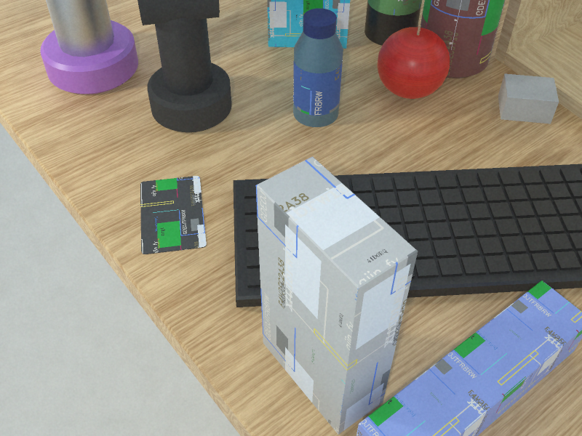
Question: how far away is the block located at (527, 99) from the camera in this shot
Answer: ~65.5 centimetres.

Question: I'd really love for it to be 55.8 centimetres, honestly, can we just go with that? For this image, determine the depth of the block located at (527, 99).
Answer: ~65.5 centimetres.

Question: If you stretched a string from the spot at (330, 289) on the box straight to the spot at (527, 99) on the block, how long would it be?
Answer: ~39.5 centimetres.

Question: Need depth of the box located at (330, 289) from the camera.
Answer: ~35.7 centimetres.

